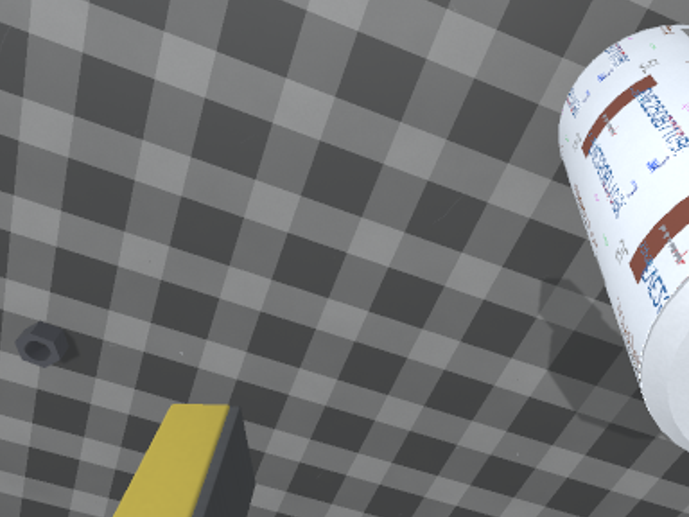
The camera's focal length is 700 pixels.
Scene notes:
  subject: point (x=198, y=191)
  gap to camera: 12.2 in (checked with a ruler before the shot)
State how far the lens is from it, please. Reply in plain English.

The depth is 12.2 in.

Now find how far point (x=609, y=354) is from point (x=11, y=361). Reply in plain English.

11.9 in

